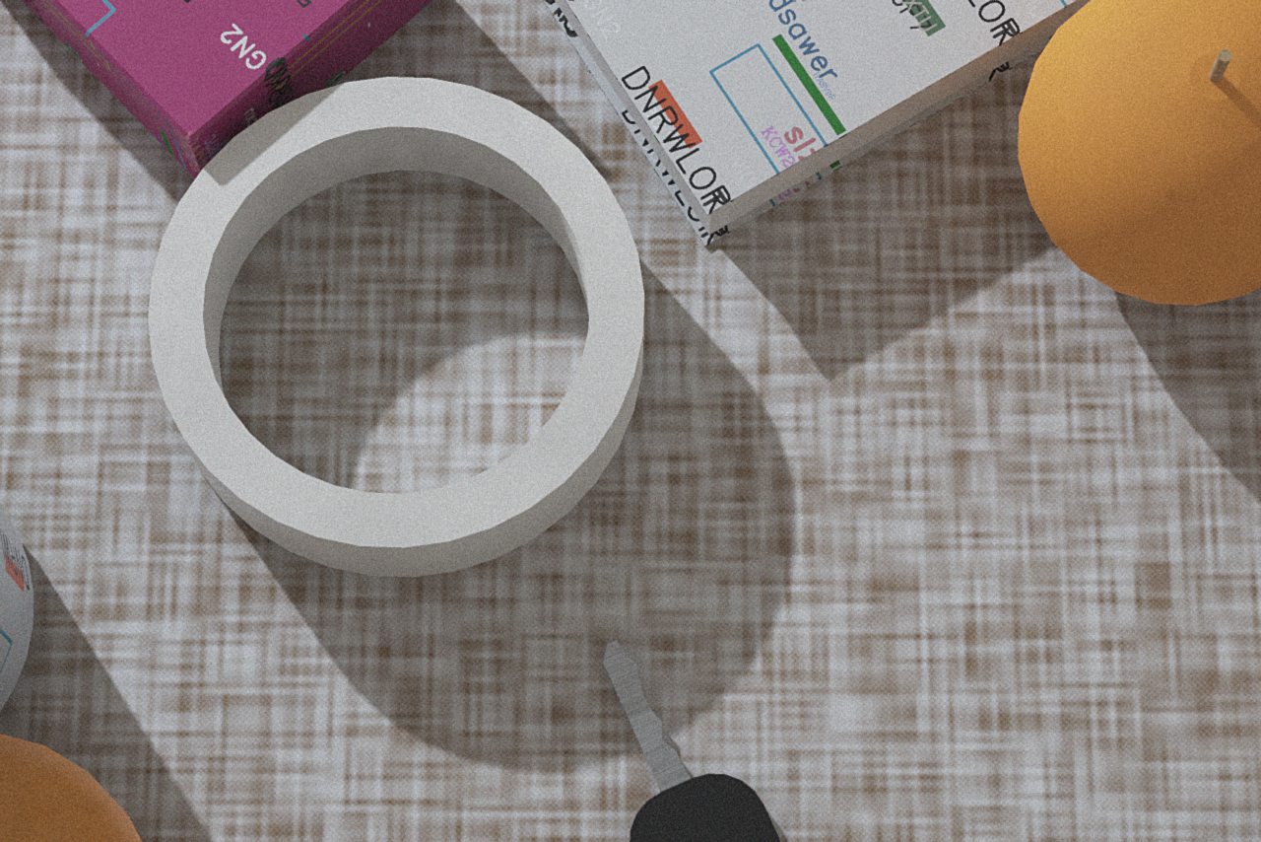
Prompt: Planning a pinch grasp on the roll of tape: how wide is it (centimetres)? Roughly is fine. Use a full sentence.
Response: The width across the roll of tape works out to 10 cm.

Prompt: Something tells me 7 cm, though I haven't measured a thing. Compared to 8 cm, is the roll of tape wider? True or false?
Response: True.

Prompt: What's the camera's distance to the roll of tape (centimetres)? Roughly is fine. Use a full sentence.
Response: Measured from the camera, the roll of tape is 62 cm away.

